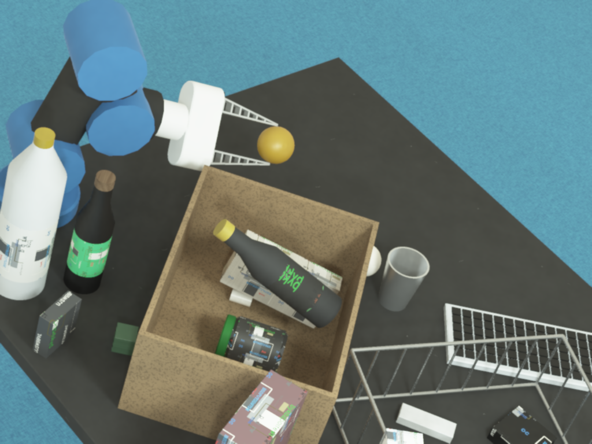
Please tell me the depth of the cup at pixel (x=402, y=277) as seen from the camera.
2.57 m
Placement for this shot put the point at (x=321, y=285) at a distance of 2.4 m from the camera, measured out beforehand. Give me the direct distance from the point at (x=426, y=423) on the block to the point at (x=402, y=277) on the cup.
0.26 m
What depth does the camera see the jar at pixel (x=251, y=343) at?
2.4 m
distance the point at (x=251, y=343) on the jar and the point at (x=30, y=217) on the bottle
0.39 m
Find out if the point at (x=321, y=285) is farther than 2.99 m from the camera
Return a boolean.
false
